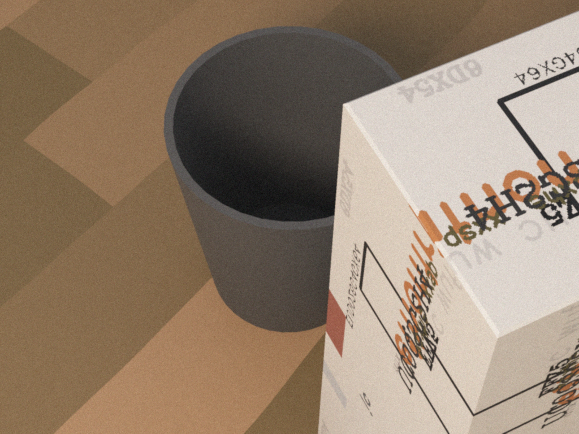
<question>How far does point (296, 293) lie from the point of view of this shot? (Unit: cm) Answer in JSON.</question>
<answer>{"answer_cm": 45.2}</answer>
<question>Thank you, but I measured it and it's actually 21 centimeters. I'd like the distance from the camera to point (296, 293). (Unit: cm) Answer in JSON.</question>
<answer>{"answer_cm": 21}</answer>
